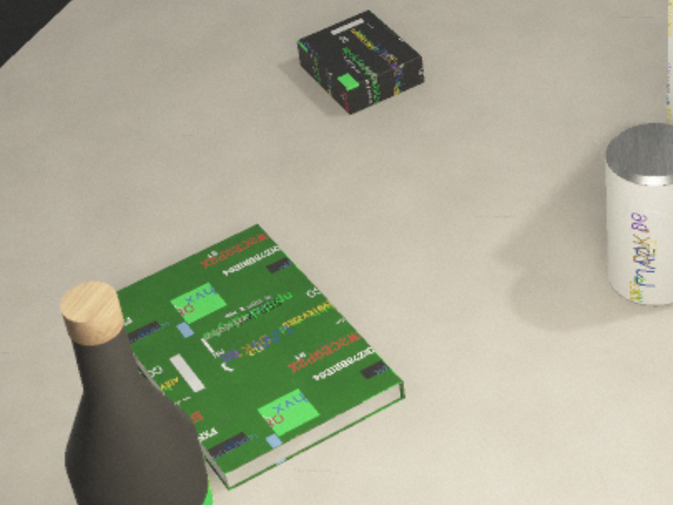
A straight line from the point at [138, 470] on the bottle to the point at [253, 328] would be 34.2 cm long.
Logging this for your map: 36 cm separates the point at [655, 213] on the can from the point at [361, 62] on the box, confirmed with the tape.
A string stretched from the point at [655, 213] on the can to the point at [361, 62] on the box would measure 36 cm.
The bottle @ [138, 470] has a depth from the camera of 92.5 cm.
